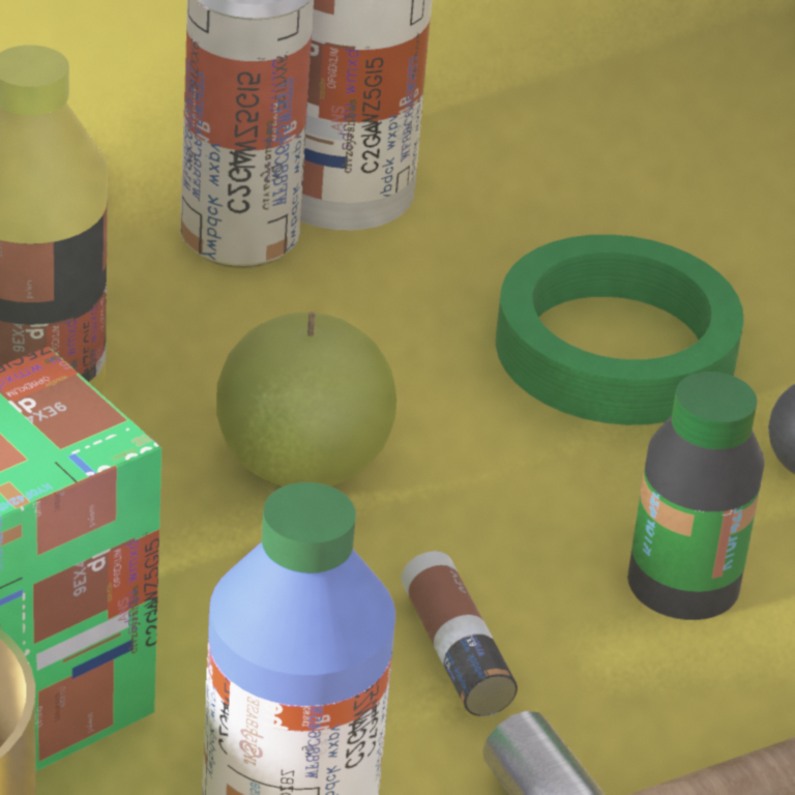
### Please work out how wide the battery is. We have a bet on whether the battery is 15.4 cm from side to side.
Around 2.1 cm.

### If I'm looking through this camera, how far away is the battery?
Around 107.6 cm.

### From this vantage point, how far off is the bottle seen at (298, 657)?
Around 94.3 cm.

